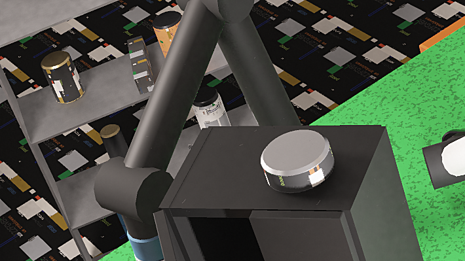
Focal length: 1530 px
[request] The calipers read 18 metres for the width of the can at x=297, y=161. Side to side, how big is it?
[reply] That 18 metres doesn't fit this picture. I'd estimate 0.08 metres.
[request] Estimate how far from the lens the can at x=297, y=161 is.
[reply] Approximately 1.81 metres
